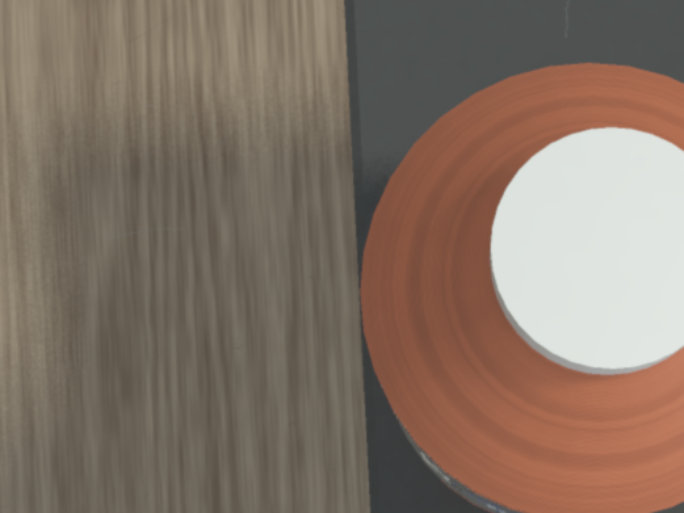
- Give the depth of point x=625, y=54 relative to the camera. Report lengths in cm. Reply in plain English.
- 55.4cm from the camera.
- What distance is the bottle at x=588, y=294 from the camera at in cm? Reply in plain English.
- It's about 35.2cm away.
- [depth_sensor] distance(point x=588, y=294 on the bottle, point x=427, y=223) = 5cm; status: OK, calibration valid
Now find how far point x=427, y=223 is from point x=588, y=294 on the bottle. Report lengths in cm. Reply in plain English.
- It comes to 5cm.
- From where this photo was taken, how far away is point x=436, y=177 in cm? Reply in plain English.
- It's 40.3cm away.
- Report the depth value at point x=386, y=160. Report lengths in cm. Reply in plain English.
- 55.6cm from the camera.
